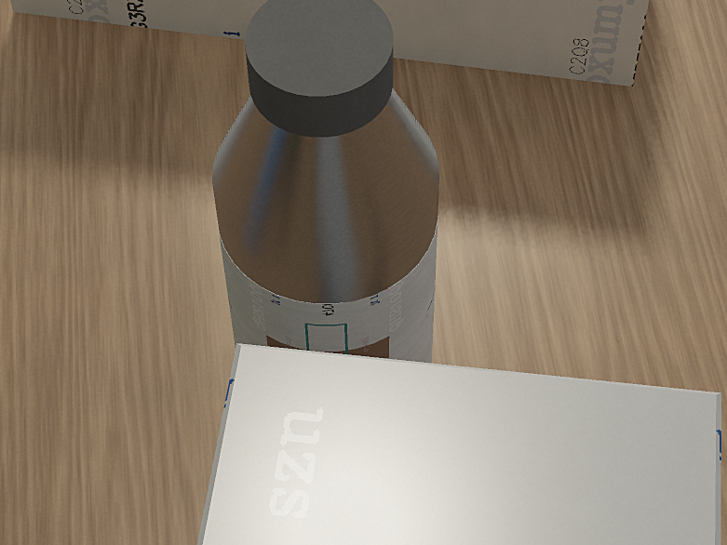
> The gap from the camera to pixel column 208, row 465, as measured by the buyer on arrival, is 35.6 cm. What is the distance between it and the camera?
35.6 cm.
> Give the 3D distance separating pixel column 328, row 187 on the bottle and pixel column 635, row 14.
~14 cm.
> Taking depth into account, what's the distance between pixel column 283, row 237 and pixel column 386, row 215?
~1.8 cm.
